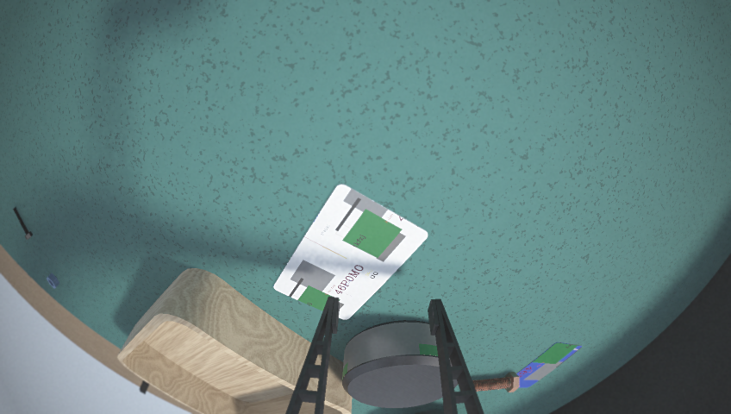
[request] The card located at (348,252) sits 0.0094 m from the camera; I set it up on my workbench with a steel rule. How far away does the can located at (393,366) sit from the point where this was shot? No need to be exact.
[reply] Maybe 0.16 m.
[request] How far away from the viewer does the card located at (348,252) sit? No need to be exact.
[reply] It looks closer to 0.16 m, so I'd double-check that 0.0094 m.
